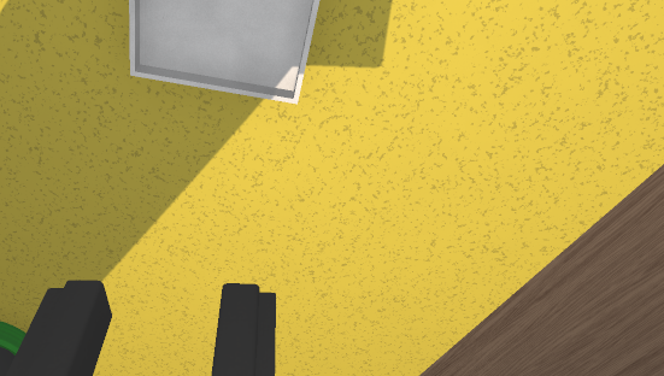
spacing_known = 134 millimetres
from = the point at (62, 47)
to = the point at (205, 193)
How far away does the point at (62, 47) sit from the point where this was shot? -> about 284 millimetres
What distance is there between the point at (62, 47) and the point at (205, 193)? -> 134 millimetres
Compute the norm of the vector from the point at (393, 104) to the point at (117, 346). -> about 352 millimetres
